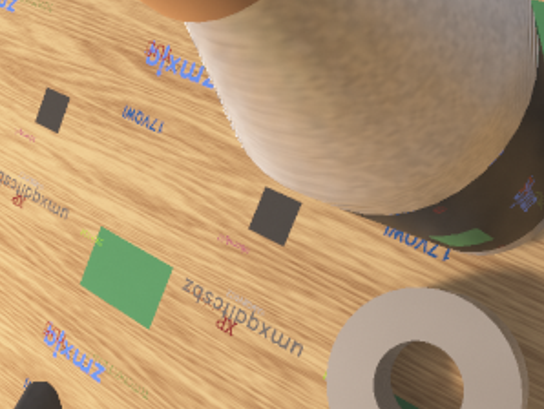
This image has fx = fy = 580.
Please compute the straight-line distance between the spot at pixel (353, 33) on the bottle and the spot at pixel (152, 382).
Taking depth into account, the spot at pixel (353, 33) on the bottle and the spot at pixel (152, 382) are 23.1 centimeters apart.

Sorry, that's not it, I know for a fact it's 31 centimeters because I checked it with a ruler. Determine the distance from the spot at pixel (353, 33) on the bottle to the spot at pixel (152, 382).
Measured point to point, the spot at pixel (353, 33) on the bottle and the spot at pixel (152, 382) are 31 centimeters apart.

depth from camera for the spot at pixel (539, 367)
Relative to the camera, the spot at pixel (539, 367) sits at a depth of 24.9 centimeters.

